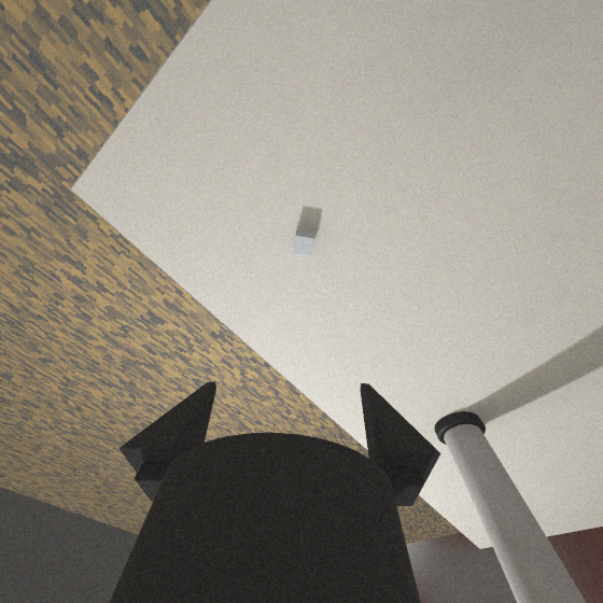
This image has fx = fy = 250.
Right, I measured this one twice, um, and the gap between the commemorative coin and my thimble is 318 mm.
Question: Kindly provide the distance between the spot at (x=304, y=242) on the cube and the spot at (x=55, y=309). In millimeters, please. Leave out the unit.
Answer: 1910

